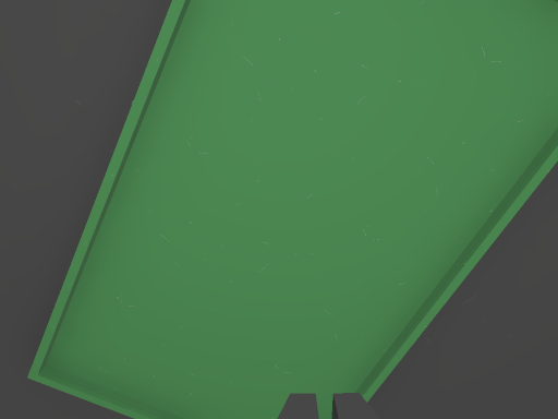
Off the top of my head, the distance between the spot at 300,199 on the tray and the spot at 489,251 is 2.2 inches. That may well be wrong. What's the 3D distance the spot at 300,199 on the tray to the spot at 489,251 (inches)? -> Straight line: 4.3 inches.
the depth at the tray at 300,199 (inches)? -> Around 8.4 inches.
